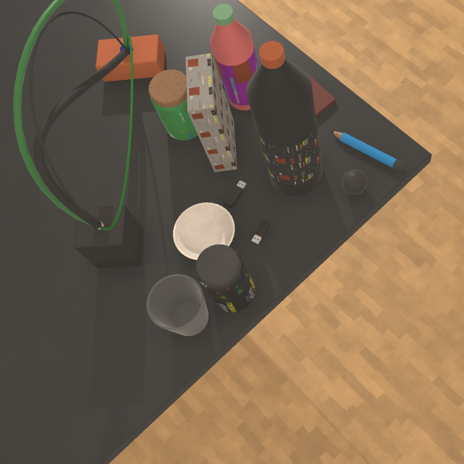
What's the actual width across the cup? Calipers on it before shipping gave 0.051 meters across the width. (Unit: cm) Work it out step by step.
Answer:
Real size = 5.1 cm (from the question)
Answer: 5.1 cm
